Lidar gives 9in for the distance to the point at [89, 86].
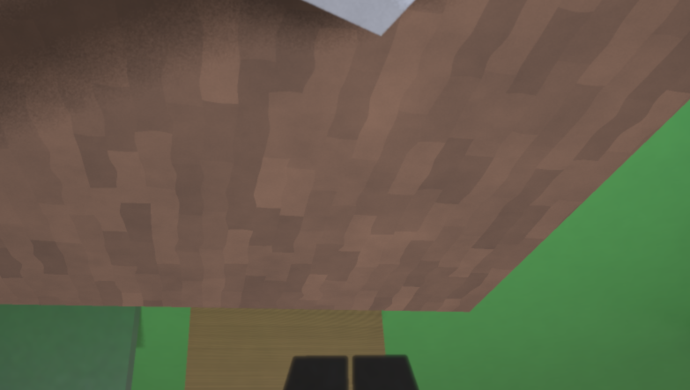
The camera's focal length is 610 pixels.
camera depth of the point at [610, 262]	74in
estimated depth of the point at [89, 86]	9in
